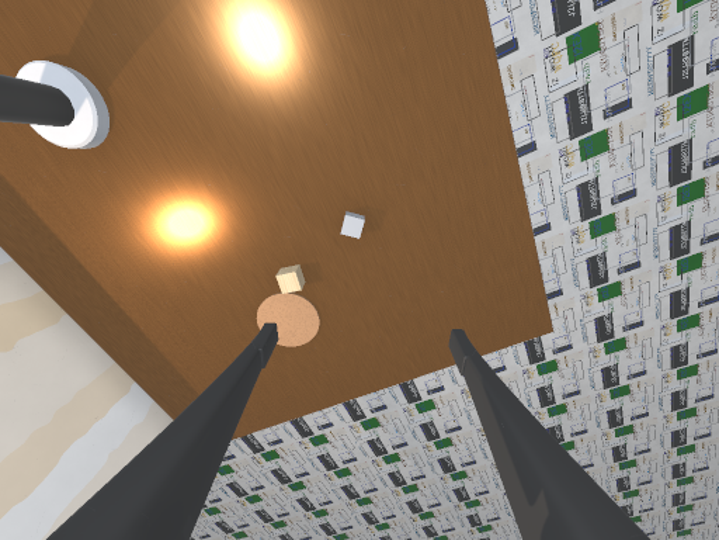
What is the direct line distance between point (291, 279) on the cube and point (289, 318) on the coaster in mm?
89
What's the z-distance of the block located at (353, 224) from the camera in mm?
367
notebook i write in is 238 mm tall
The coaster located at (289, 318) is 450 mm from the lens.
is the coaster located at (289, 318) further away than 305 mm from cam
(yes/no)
yes
